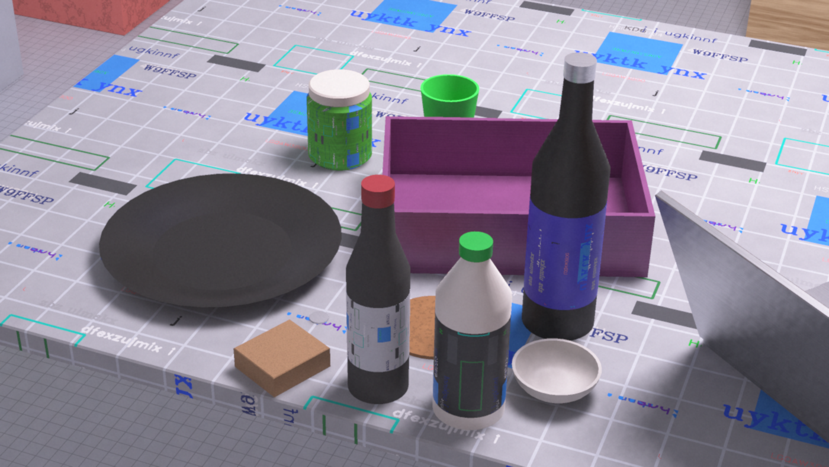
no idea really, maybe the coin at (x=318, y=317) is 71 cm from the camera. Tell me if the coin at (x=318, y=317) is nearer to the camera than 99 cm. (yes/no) No.
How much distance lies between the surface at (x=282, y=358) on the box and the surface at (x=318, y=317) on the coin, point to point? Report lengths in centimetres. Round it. 10 cm.
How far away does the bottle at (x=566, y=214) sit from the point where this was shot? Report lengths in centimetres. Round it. 135 cm.
